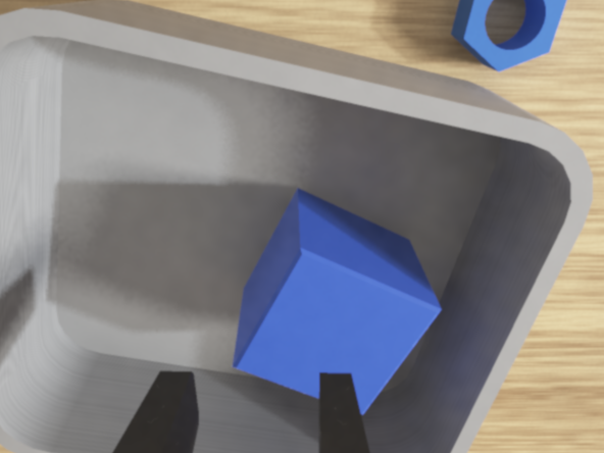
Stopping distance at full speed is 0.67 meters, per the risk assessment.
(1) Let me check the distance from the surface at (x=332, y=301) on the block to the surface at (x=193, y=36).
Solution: 0.057 meters
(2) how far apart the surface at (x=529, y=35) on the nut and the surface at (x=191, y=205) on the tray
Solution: 0.089 meters
